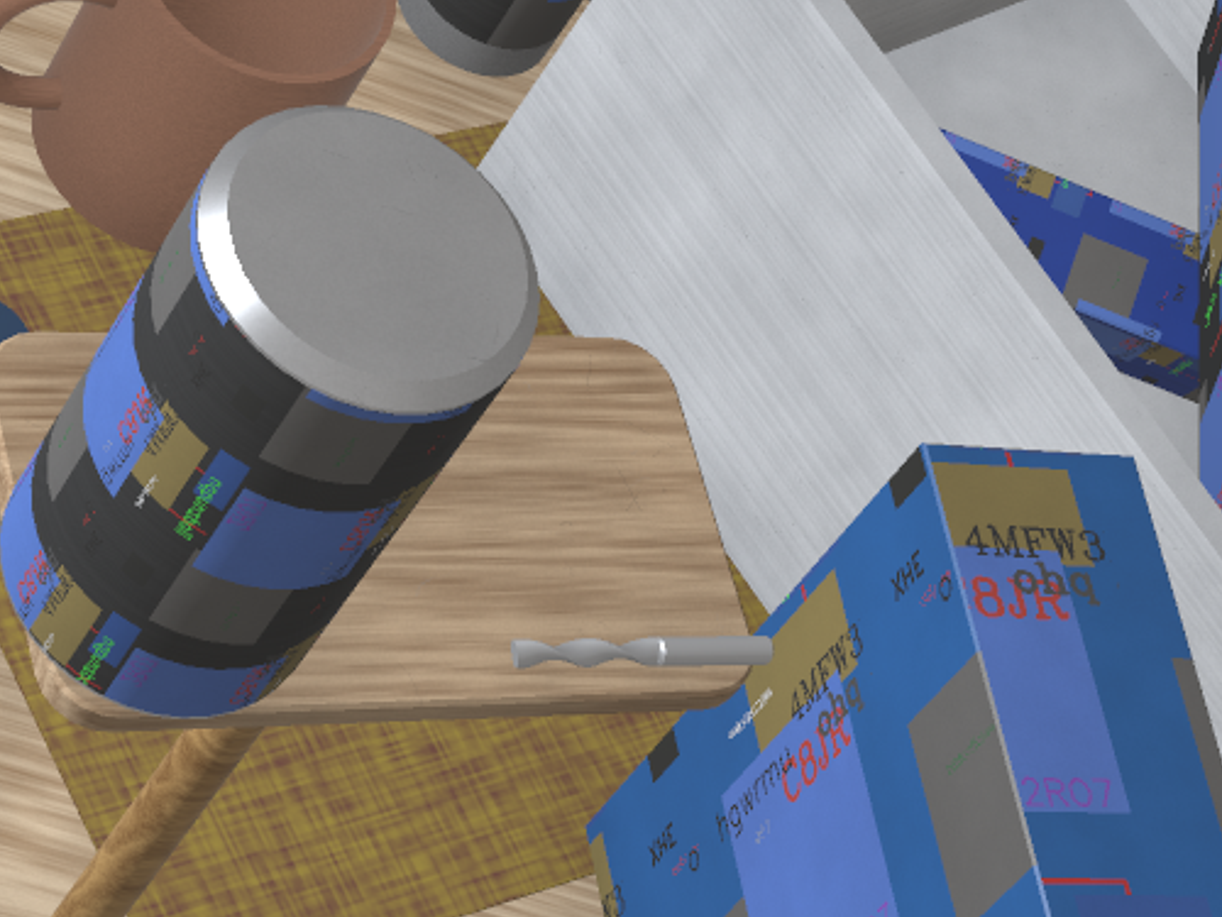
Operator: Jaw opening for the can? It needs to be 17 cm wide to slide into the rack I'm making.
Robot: 6.4 cm
